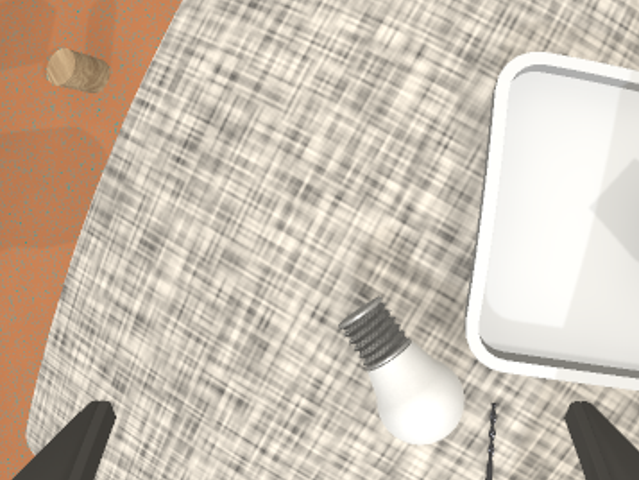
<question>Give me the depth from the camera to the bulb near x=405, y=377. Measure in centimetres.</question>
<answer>22.8 centimeters</answer>
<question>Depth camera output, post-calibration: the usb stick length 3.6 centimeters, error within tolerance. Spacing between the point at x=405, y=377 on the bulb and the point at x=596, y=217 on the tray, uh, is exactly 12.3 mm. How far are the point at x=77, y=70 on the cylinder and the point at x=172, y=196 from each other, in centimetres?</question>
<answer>9.1 centimeters</answer>
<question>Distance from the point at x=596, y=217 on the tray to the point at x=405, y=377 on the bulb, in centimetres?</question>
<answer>It looks closer to 12.3 centimeters, so I'd double-check that 12.3 mm.</answer>
